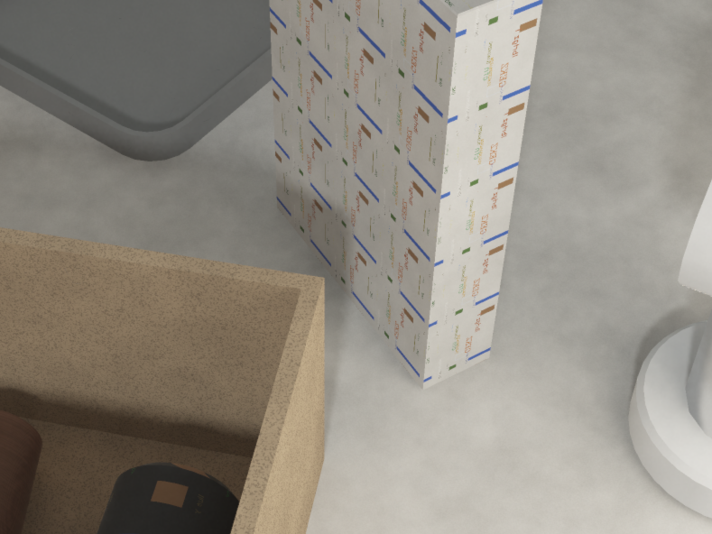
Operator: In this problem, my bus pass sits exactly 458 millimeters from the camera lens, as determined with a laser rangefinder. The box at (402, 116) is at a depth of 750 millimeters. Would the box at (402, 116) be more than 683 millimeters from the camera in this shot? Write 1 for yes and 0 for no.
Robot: 1
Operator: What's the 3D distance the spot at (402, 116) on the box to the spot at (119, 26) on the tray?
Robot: It comes to 439 millimeters.
